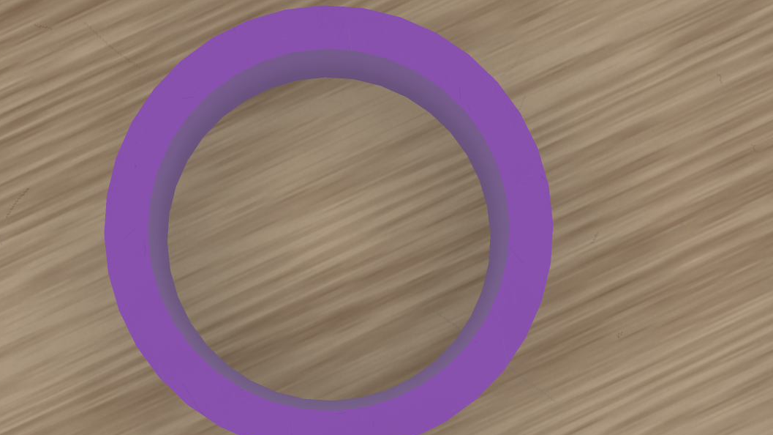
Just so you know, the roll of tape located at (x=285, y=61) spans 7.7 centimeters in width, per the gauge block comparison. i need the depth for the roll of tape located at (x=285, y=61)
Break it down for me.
Physical span ≈ 7.7 cm, as given
Opposite edges: (143, 106), (514, 353)
Span in the image = √((514 − 143)² + (353 − 106)²) = 446 px
Focal length ≈ 1900 px
Distance = focal length × physical span / span in the image = 1900 × 7.7 / 446 = 32.8 cm
